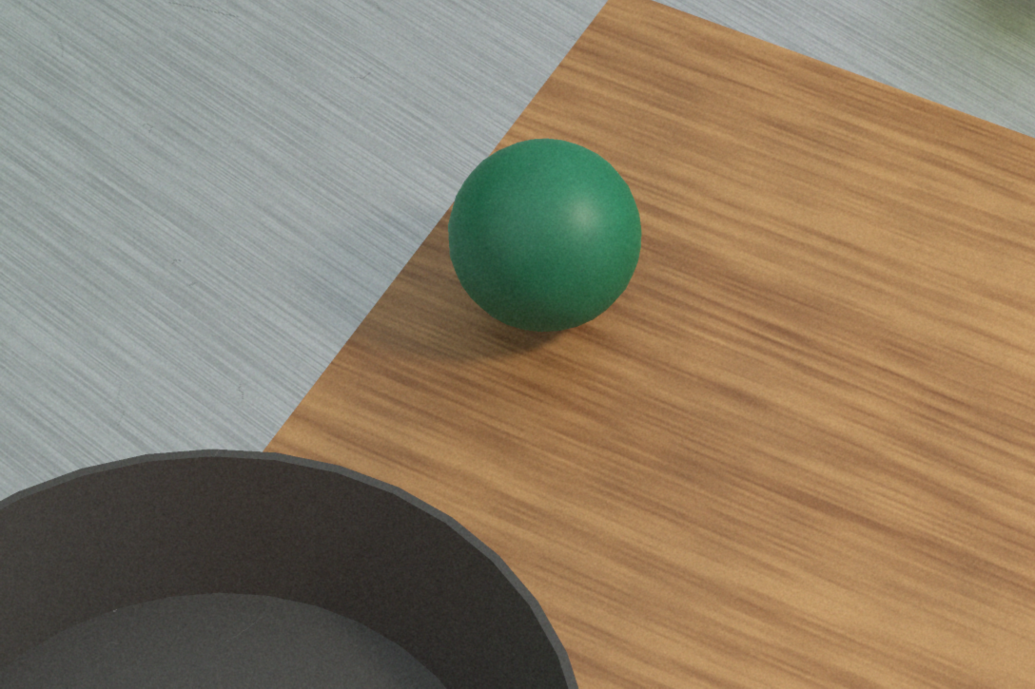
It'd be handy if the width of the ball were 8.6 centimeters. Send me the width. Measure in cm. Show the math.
Distance ≈ 98.1 cm
Edge pixels: (448, 235), (640, 235)
Size in the image = 640 − 448 = 192 px
Focal length ≈ 2890 px
True size = distance × size in the image / focal length = 98.1 × 192 / 2890 = 6.5 cm
